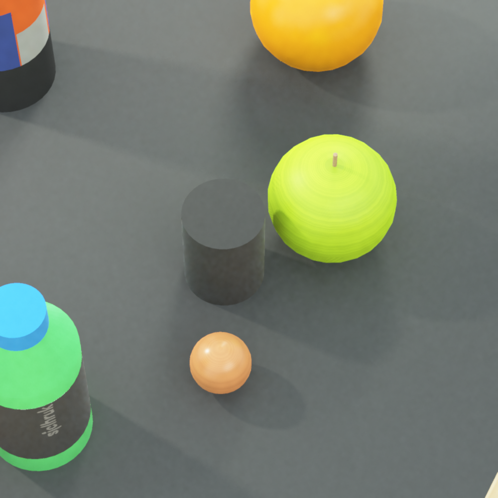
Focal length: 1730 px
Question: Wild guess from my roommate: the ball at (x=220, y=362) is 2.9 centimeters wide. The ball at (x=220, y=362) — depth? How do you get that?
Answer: Actual size ≈ 3.3 cm
Endpoints: (189, 363), (251, 363)
Size in pixels = 251 − 189 = 62 px
Distance = focal length × actual size ÷ size in pixels = 1730 × 3.3 ÷ 62 = 92.1 cm
